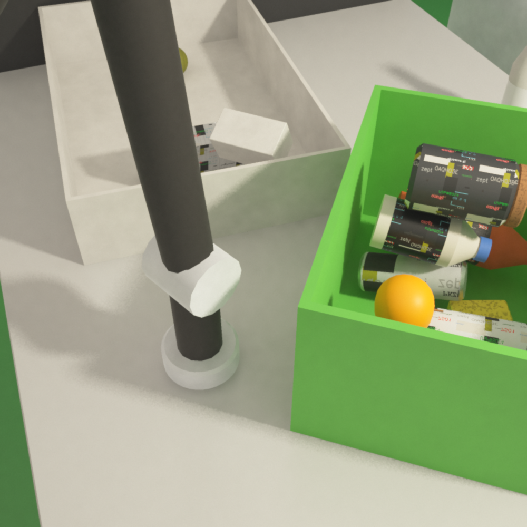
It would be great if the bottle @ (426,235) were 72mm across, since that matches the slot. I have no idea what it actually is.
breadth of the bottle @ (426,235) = 58mm
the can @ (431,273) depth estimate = 806mm
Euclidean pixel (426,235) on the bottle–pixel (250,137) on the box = 303mm
